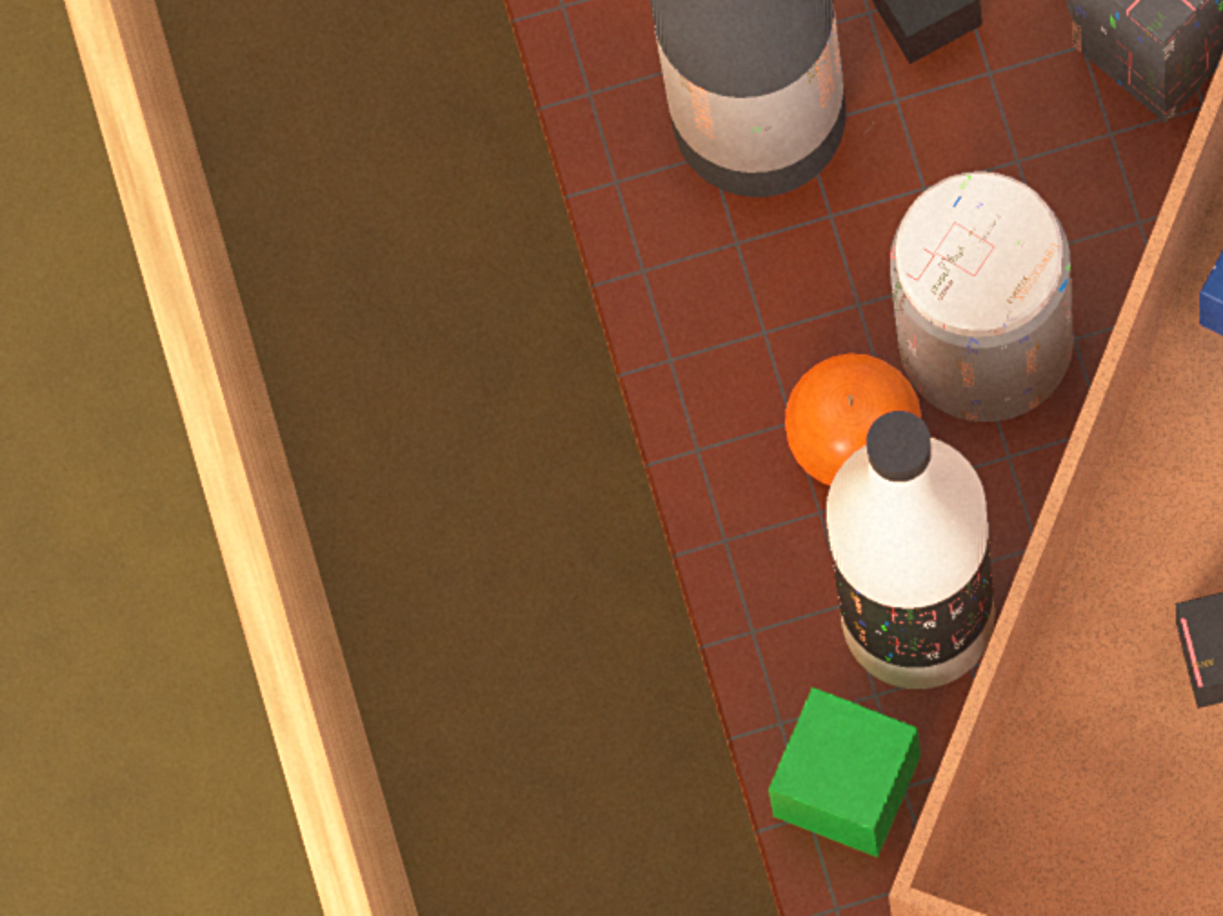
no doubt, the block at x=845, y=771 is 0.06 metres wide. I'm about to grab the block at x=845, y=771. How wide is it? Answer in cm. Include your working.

Real size = 6.0 cm (from the question)
There's nothing to calculate: the width is 6.0 cm.
